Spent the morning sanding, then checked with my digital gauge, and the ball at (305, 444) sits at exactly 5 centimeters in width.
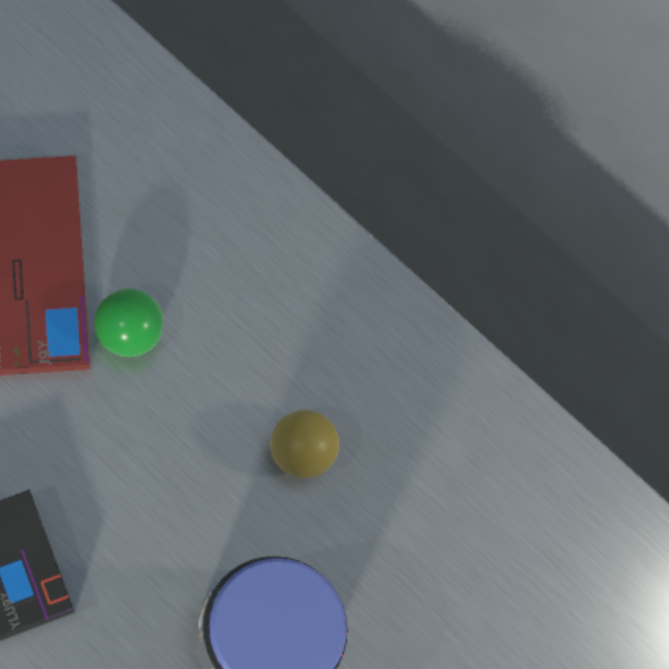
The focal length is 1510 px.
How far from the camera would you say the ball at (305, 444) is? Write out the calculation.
Physical size = 5.0 cm (from the question)
Endpoints: (270, 444), (338, 444)
Size in the image = 338 - 270 = 68 px
Depth = focal length * physical size / size in the image = 1510 * 5.0 / 68 = 111.0 cm
